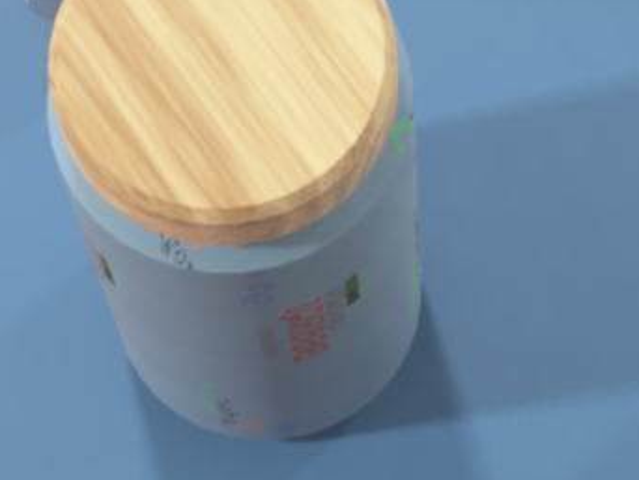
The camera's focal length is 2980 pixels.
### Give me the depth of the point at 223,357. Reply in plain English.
In camera coordinates, the point at 223,357 has a depth of 56 cm.

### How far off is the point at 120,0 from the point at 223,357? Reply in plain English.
A straight line from the point at 223,357 to the point at 120,0 would be 8 cm long.

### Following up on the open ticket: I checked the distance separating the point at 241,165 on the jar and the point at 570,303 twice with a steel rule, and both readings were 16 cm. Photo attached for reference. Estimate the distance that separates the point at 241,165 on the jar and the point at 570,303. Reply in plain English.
A string stretched from the point at 241,165 on the jar to the point at 570,303 would measure 16 cm.

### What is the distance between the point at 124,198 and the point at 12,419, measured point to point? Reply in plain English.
The direct distance between the point at 124,198 and the point at 12,419 works out to 15 cm.

